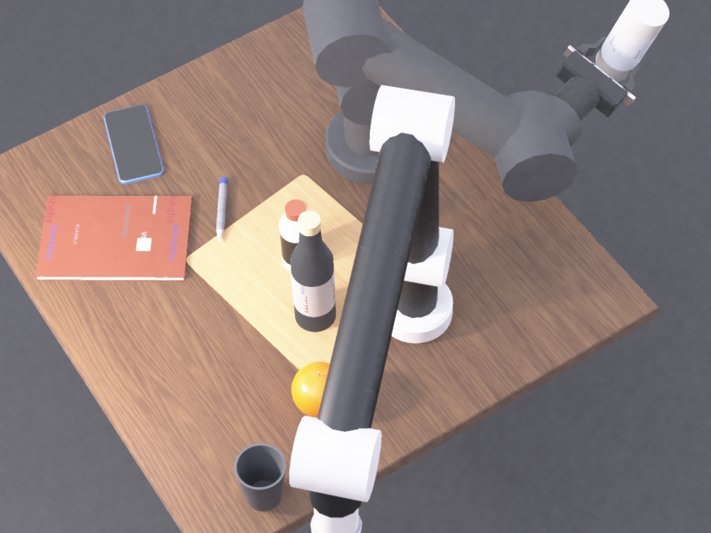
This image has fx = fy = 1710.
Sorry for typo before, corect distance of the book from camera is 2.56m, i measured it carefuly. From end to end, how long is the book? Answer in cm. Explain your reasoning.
Depth = 256.0 cm (as stated)
Opposite edges: (41, 237), (188, 238)
Span in pixels = √((188 − 41)² + (238 − 237)²) = 147 px
True span = depth × span in pixels ÷ focal length = 256.0 × 147 ÷ 1710 = 22.0 cm
